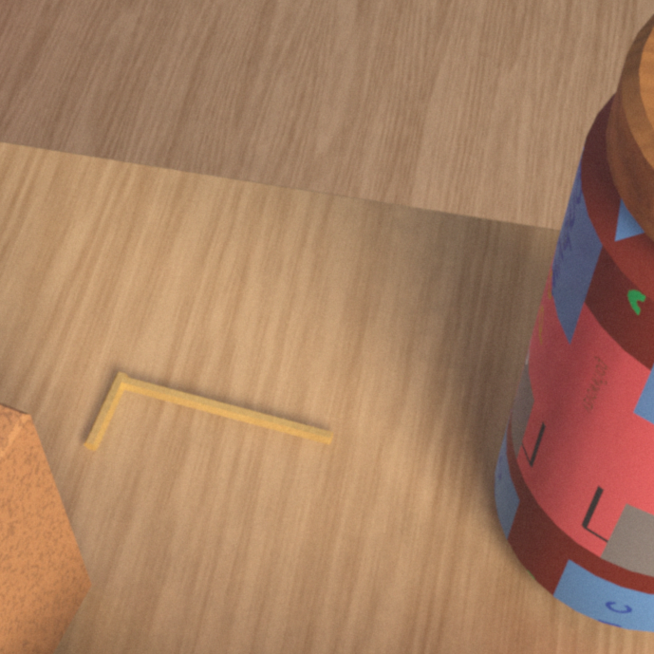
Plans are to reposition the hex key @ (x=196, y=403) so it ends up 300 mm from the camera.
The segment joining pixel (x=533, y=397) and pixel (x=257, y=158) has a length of 1287 mm.
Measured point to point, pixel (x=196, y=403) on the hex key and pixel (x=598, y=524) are 102 mm apart.
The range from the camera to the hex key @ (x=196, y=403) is 290 mm.
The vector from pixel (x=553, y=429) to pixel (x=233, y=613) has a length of 84 mm.
